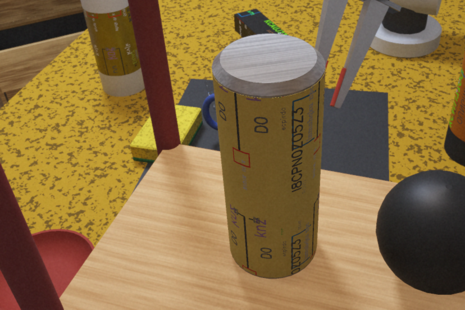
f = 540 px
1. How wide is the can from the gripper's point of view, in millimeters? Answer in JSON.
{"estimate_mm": 50}
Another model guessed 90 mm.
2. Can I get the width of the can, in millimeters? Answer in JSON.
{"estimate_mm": 50}
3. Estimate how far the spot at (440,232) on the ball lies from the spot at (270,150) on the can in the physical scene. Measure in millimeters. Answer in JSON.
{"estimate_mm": 93}
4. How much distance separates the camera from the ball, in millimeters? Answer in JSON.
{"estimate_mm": 264}
